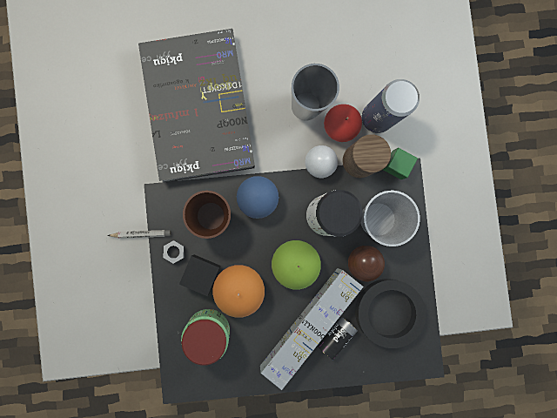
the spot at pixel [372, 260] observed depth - 79.9 centimeters
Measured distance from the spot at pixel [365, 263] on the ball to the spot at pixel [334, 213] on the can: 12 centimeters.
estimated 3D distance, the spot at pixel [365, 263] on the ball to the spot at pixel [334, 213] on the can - 12 centimeters
